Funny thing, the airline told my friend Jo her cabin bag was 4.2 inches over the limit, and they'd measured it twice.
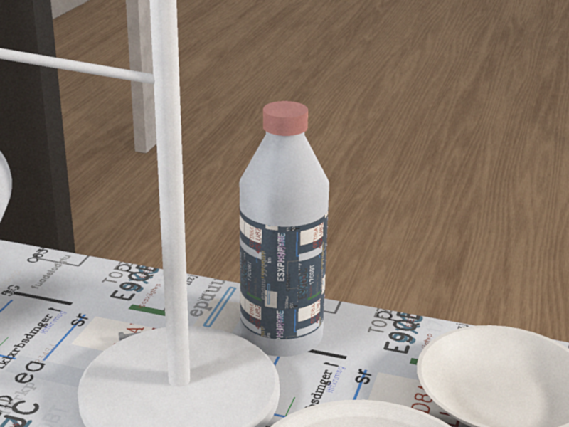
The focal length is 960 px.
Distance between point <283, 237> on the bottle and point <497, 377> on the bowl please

7.1 inches

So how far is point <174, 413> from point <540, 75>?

105.7 inches

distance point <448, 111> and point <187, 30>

44.2 inches

